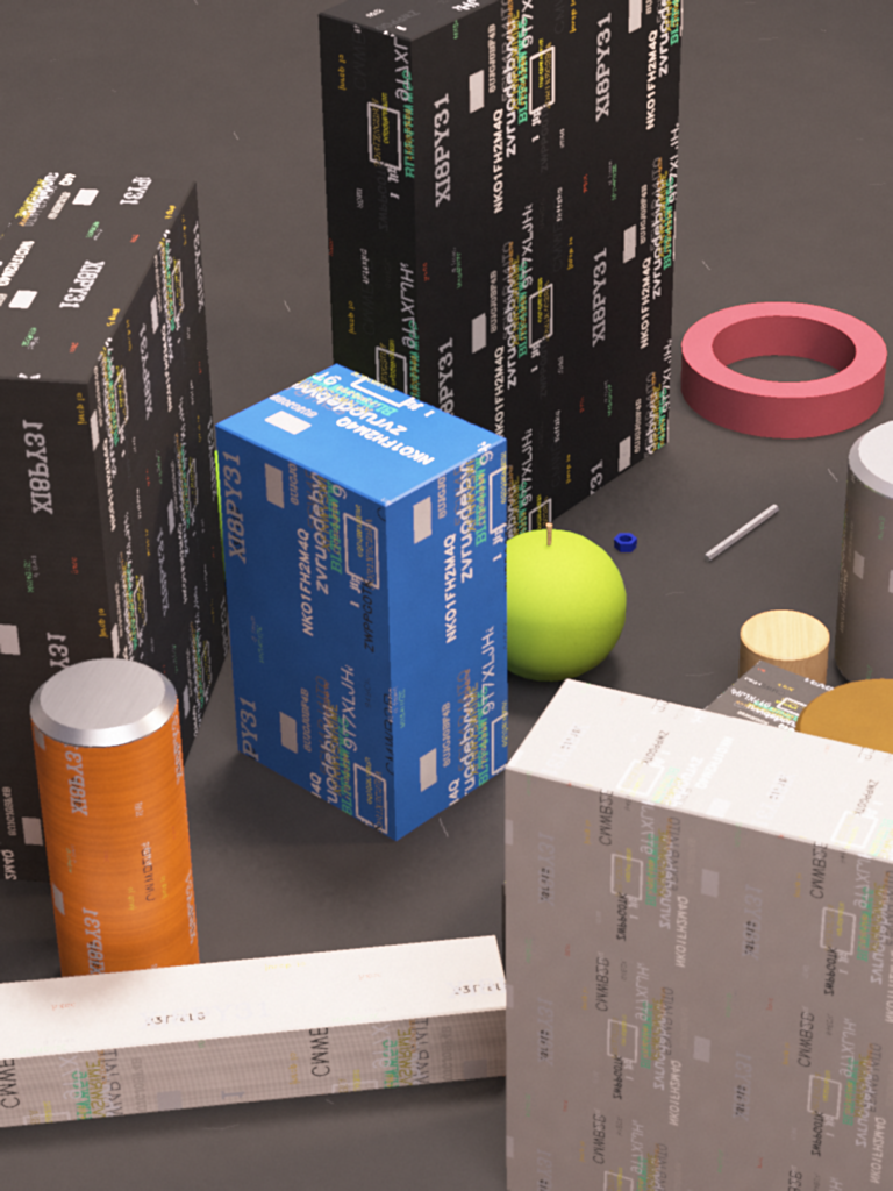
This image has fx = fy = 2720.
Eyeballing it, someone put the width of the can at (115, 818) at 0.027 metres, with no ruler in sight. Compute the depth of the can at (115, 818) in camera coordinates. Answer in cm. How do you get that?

Real size ≈ 5.2 cm
Endpoints: (43, 822), (185, 808)
Apparent size = sqrt((185 - 43)^2 + (822 - 808)^2) = 143 px
Depth = focal length * real size / apparent size = 2720 * 5.2 / 143 = 98.9 cm
